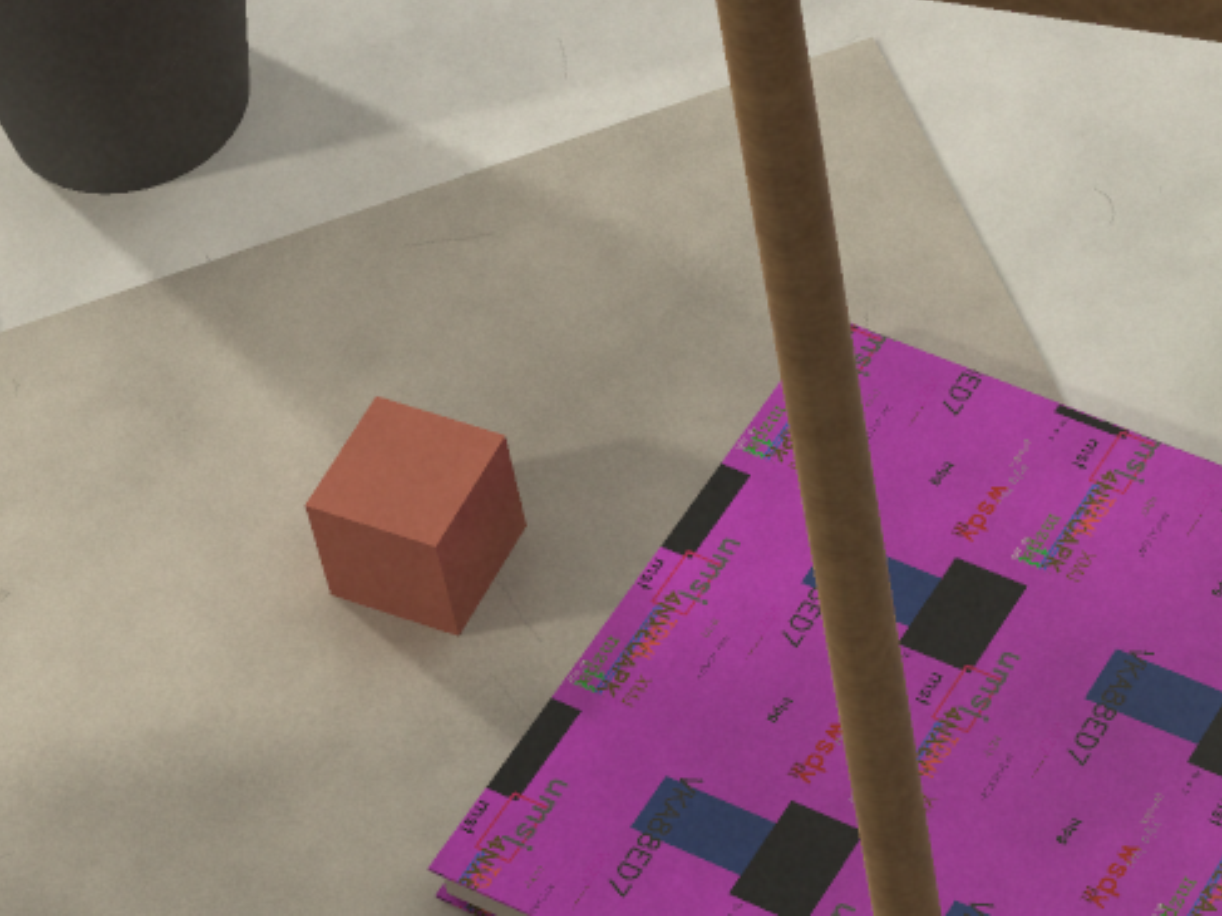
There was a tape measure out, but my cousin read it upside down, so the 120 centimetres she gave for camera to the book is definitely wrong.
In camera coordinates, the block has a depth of 106.7 centimetres.
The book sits 104.6 centimetres from the camera.
